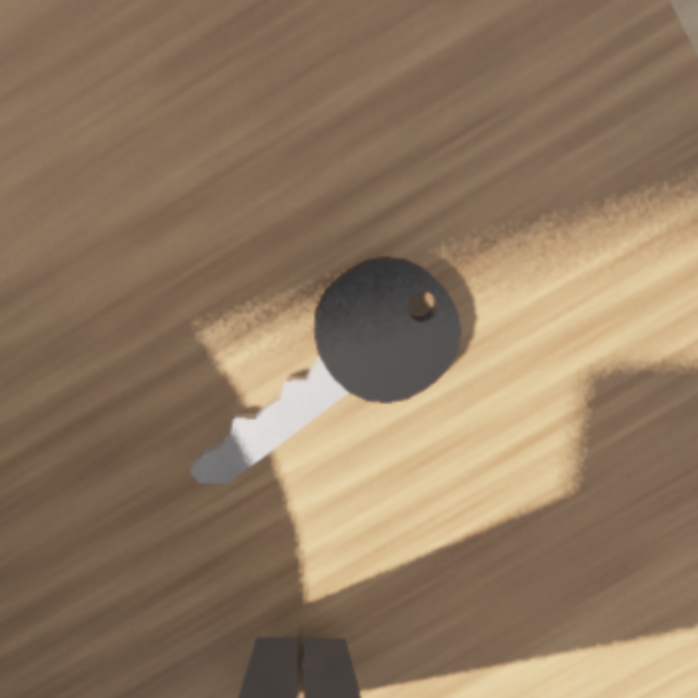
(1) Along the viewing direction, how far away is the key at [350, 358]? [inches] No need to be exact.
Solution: 4 inches
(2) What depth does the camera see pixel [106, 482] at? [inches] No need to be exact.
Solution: 5 inches
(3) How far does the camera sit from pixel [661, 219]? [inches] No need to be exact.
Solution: 4 inches
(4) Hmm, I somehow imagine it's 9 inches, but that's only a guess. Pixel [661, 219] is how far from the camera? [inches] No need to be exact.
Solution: 4 inches
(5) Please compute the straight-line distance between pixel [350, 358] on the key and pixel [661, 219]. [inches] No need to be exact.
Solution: 2 inches
